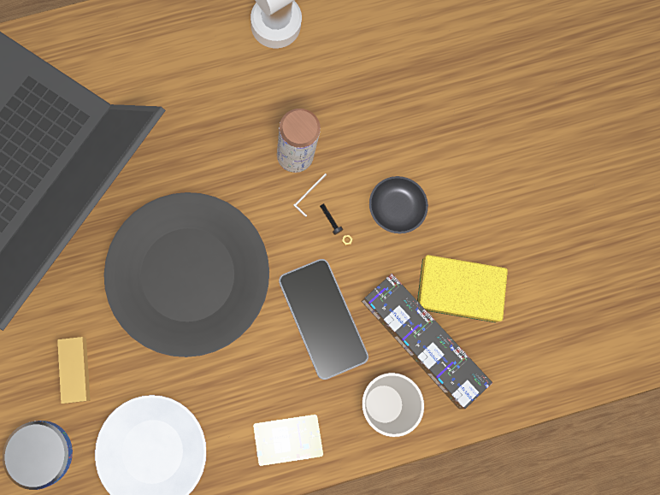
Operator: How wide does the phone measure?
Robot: Just about 7.3 cm.
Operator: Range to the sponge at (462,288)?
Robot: Estimated at 114.8 cm.
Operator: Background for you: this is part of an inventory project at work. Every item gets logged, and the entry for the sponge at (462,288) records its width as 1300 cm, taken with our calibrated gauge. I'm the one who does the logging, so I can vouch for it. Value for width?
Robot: I think there's been a mix-up: it looks like 7.4 cm, not 1300 cm.
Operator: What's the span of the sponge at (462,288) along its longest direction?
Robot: close to 11.4 cm
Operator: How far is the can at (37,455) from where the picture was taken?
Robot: About 109.2 cm.
